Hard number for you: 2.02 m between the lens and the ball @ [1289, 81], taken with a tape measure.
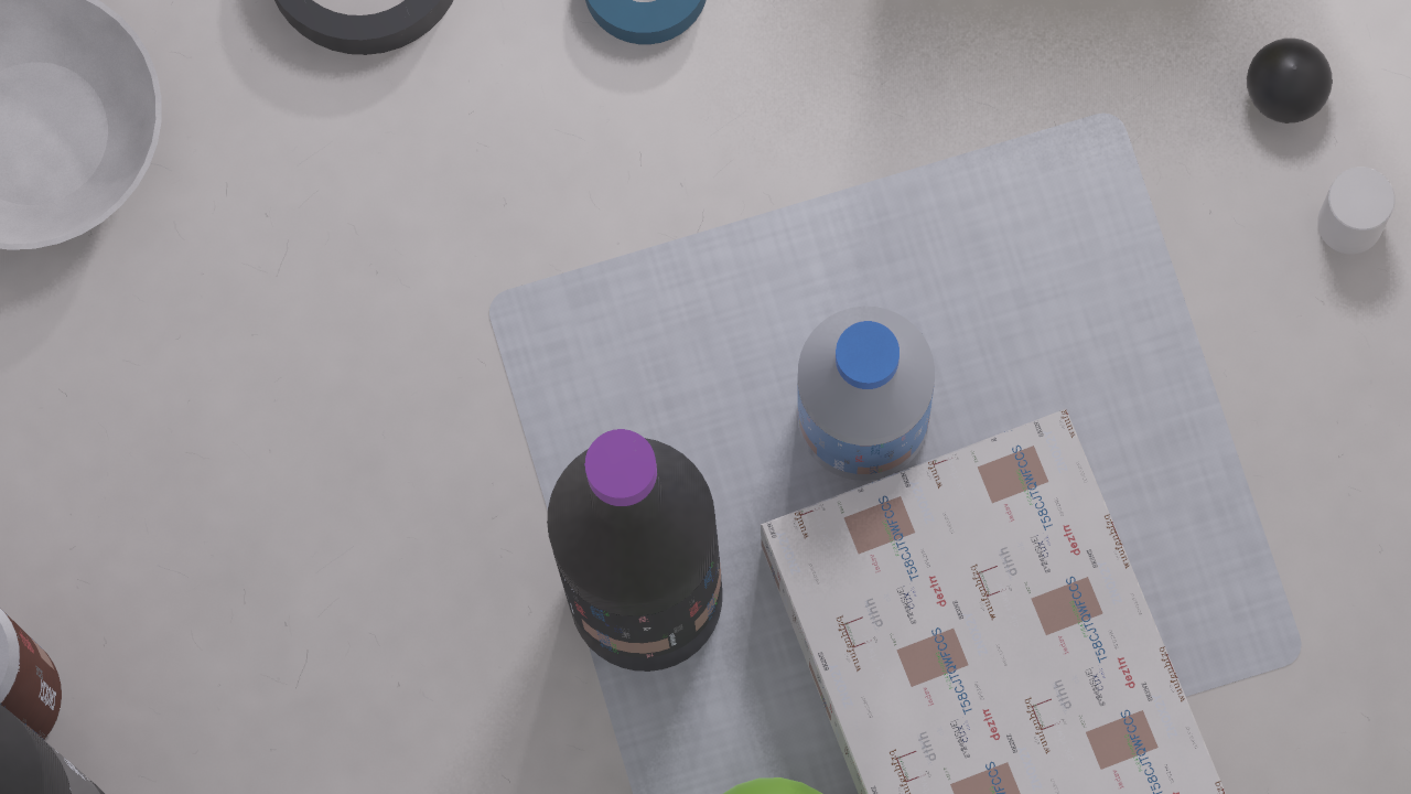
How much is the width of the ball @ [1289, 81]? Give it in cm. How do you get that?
Depth = 202.0 cm (given)
Endpoints: (1247, 80), (1332, 80)
Apparent size = 1332 - 1247 = 85 px
Focal length ≈ 4110 px
Real size = depth * apparent size / focal length = 202.0 * 85 / 4110 = 4.2 cm
